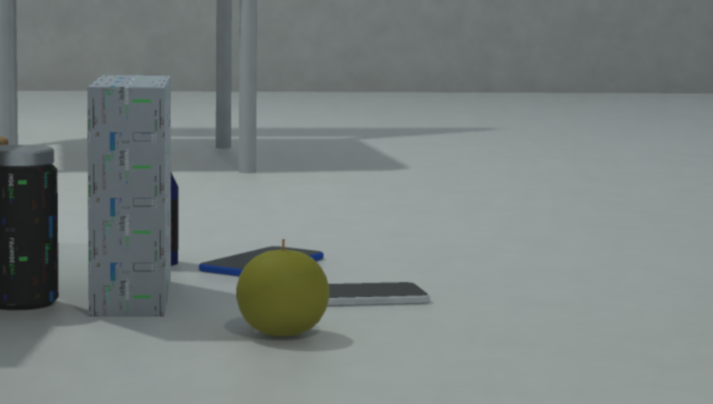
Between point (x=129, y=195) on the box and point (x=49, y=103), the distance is 252 centimeters.
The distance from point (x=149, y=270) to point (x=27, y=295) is 12 centimeters.
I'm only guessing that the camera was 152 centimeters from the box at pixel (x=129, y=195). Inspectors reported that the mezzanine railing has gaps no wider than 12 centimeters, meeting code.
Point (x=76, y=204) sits 221 centimeters from the camera.
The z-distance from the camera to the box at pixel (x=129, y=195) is 148 centimeters.
